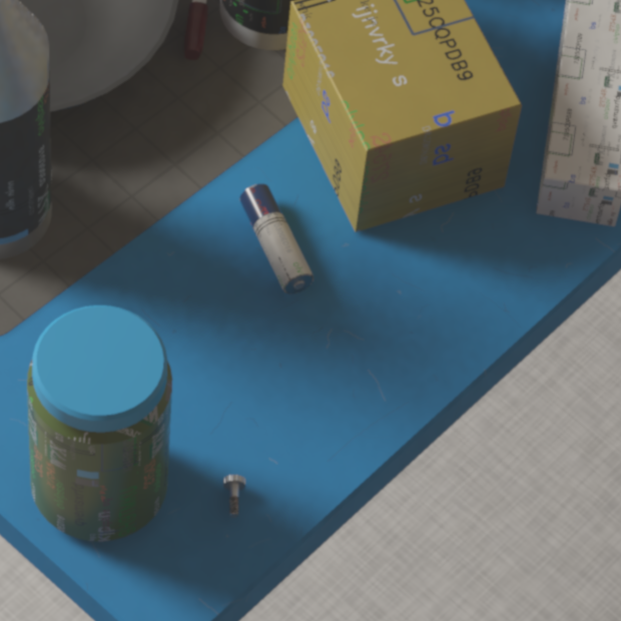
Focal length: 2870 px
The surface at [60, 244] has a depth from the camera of 1.6 m.
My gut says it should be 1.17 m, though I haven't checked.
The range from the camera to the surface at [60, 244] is 1.6 m.
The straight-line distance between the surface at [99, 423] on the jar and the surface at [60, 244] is 0.22 m.
